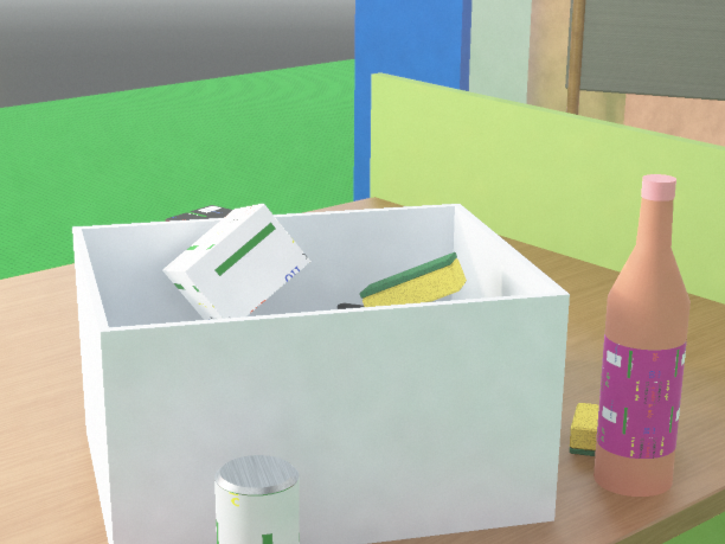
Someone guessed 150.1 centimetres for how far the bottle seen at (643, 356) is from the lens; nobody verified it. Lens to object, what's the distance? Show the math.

Real span ≈ 7.4 cm
Endpoints: (605, 331), (686, 339)
Span in pixels = √((686 − 605)² + (339 − 331)²) = 81 px
Focal length ≈ 1410 px
Distance from the camera = focal length × real span ÷ span in pixels = 1410 × 7.4 ÷ 81 = 128.8 cm
